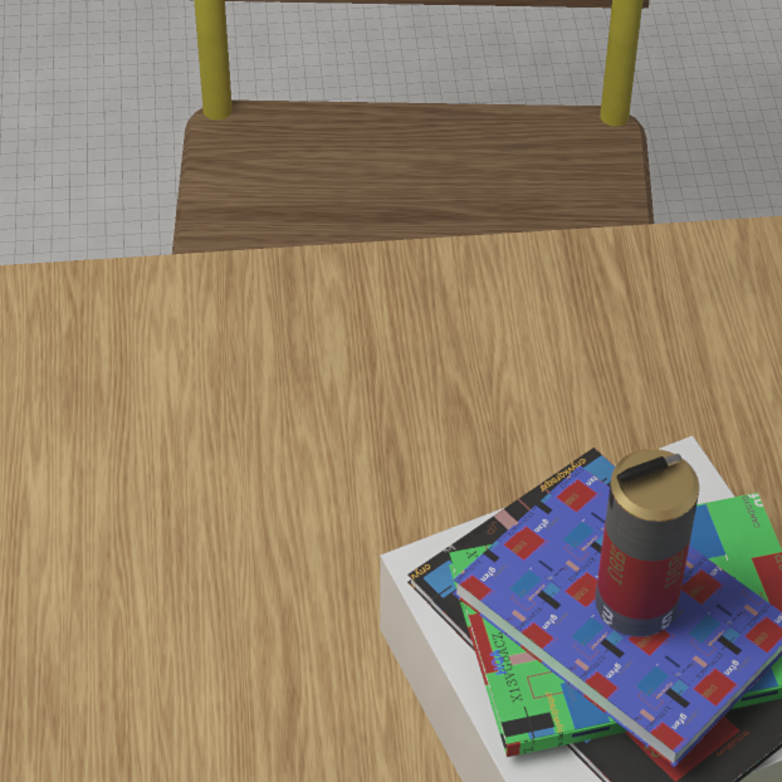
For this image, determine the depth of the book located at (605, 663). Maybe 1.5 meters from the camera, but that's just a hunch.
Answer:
~1.39 meters
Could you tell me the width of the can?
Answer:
~0.05 meters
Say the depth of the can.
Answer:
~1.32 meters
